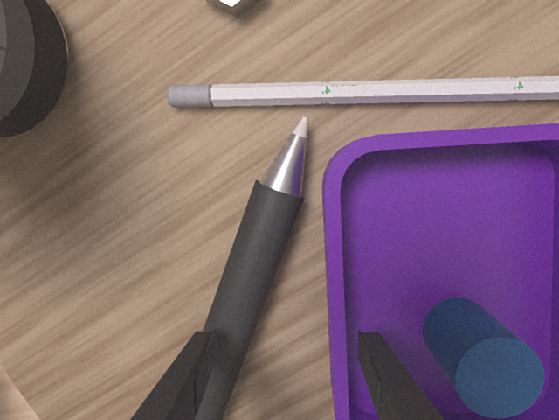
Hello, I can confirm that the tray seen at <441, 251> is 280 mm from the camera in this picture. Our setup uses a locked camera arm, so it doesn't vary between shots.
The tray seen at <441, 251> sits 280 mm from the camera.
